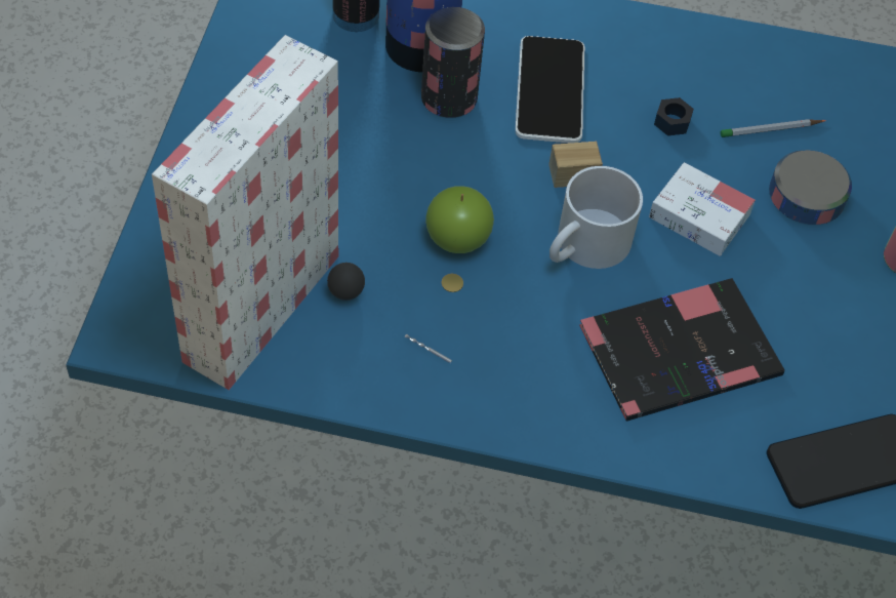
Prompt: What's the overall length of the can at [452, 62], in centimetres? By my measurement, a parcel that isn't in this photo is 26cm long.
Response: 13cm

